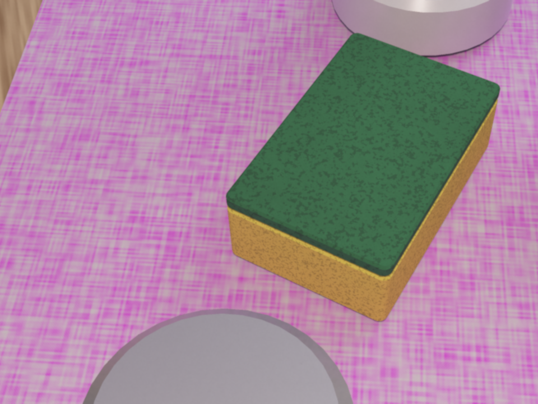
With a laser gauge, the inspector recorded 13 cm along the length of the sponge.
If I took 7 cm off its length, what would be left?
6 cm.

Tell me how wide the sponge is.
Around 8.9 cm.

